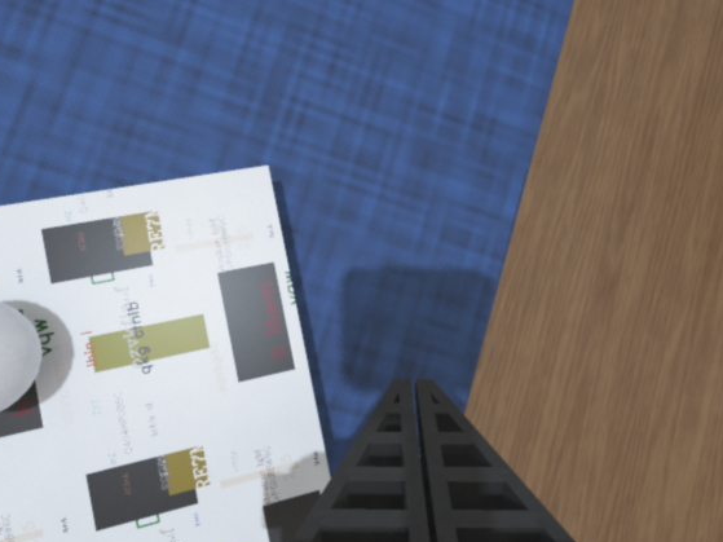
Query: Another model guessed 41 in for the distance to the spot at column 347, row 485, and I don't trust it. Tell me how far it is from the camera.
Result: 3.7 in.
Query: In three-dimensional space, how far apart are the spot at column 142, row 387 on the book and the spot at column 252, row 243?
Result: 2 in.
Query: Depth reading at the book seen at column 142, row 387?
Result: 5.5 in.
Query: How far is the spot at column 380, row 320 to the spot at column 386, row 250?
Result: 1 in.
